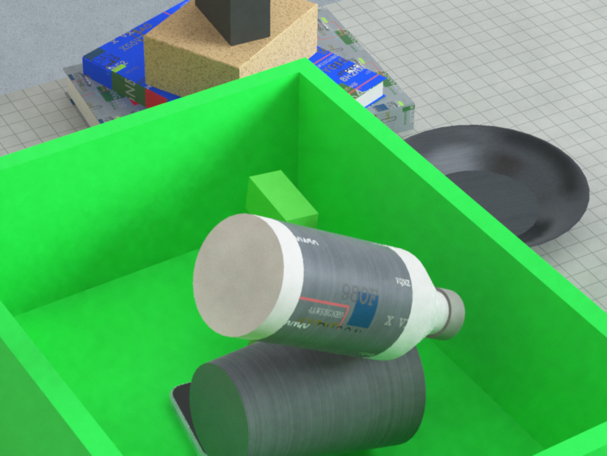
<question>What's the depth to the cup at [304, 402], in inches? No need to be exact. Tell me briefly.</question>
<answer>Roughly 42 inches.</answer>
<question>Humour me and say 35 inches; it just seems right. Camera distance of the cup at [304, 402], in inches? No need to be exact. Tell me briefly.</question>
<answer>Maybe 42 inches.</answer>
